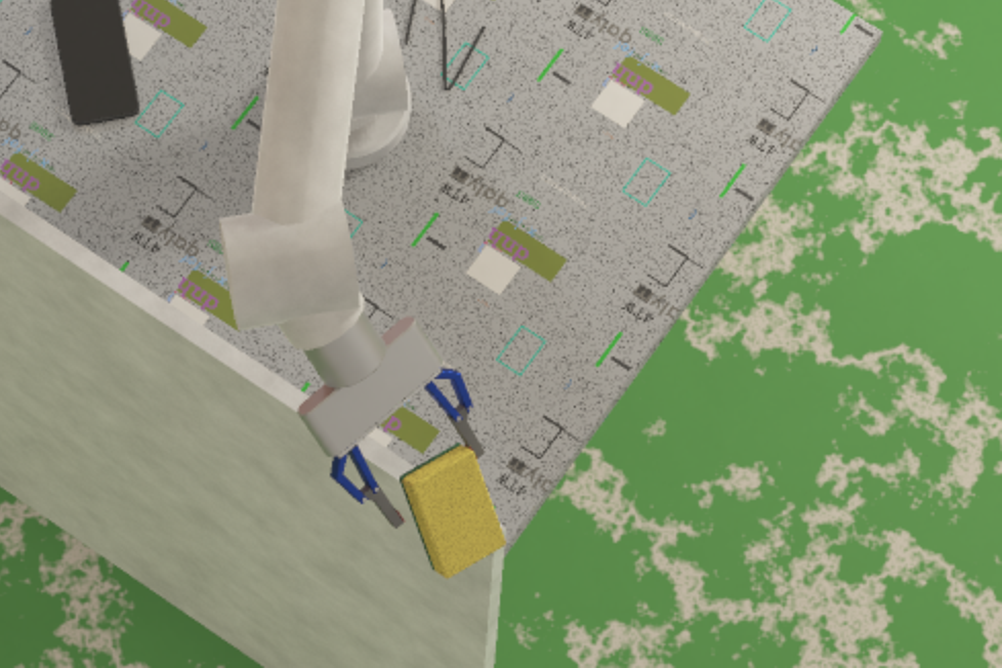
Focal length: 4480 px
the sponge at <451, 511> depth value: 4.2 metres.
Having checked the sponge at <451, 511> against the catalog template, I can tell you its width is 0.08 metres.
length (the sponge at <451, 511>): 0.12 metres.
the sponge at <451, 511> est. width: 0.08 metres.
